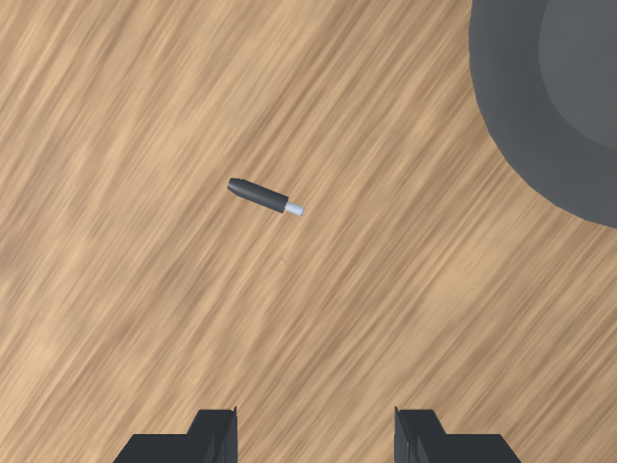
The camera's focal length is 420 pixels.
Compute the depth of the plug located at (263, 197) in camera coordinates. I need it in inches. Roughly 9.5in.
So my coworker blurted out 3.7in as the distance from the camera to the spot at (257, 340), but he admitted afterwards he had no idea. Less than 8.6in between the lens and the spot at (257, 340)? No.
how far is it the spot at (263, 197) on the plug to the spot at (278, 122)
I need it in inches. Roughly 1.8in.
